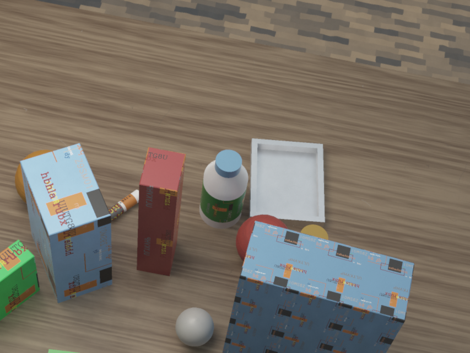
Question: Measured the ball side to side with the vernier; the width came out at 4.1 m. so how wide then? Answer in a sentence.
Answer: It looks closer to 4.1 centimeters, so I'd double-check that 4.1 m.

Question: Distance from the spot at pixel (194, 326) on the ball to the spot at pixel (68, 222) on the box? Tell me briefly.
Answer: Around 18.9 centimeters, point to point.

